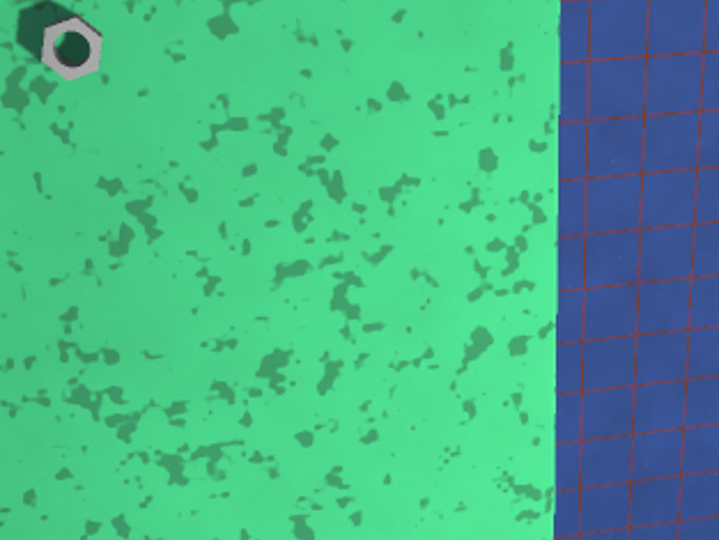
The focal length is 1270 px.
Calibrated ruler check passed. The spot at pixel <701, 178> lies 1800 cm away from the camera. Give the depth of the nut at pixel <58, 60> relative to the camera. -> ~37.1 cm
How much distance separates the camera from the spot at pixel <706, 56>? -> ~108.7 cm
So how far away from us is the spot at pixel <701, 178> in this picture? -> It looks closer to 112.3 cm, so I'd double-check that 1800 cm.
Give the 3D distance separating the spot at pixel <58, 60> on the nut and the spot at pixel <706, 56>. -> ~82.2 cm
